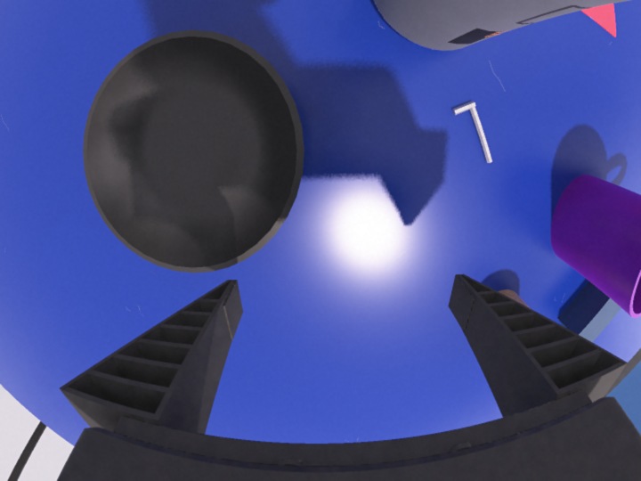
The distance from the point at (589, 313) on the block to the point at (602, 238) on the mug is 10.9 cm.
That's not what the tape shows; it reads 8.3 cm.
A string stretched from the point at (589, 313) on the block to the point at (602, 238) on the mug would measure 8.3 cm.
